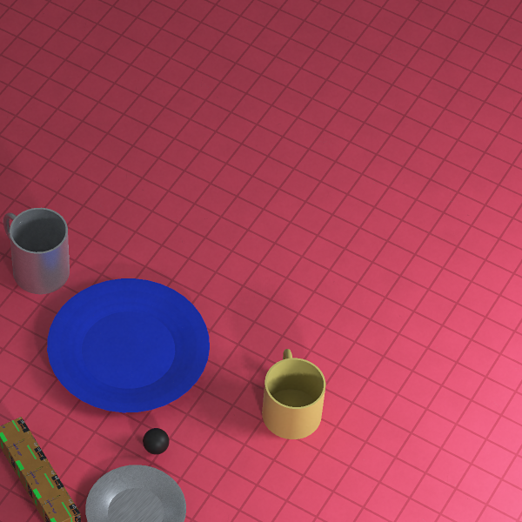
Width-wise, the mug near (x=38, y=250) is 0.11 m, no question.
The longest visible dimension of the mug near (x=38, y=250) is 0.16 m.
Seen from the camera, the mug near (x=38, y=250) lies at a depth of 3.94 m.
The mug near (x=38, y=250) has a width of 0.11 m.
